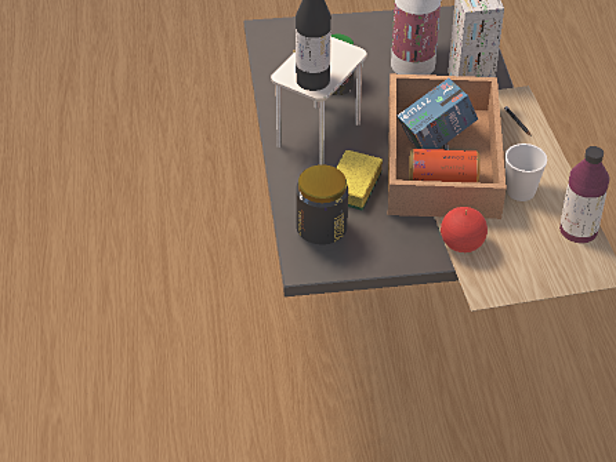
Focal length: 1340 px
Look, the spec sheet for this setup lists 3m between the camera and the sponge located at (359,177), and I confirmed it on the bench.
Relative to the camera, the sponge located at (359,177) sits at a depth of 3m.
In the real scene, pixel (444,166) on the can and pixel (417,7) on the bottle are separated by 0.43m, point to point.
